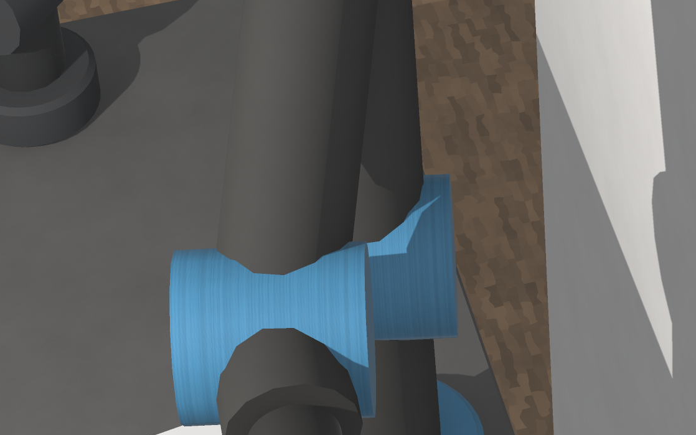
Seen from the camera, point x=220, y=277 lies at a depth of 1.79 m.
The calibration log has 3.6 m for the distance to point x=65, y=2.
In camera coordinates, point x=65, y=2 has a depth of 3.6 m.
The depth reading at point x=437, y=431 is 2.13 m.
